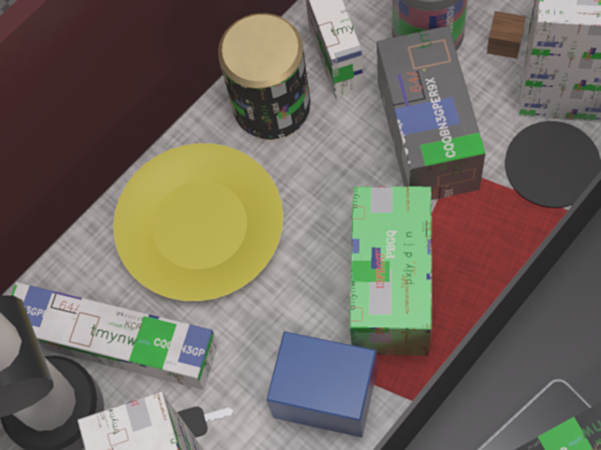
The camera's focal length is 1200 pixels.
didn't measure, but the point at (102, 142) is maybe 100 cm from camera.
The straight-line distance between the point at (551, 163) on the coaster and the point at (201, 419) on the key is 39 cm.
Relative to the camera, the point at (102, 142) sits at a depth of 125.2 cm.
